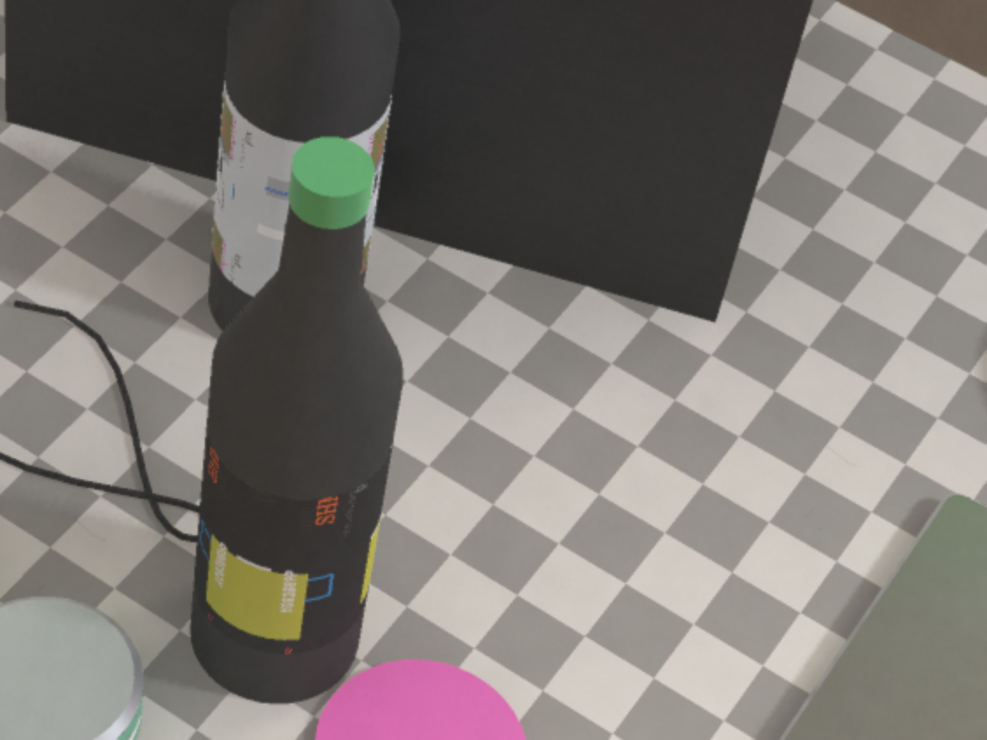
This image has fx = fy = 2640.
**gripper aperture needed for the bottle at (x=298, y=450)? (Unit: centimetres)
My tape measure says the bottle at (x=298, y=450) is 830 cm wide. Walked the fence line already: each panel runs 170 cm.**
Roughly 7.4 cm. The 830 cm figure must have the wrong number or unit.

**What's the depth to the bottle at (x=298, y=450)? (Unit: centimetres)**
roughly 101.8 cm

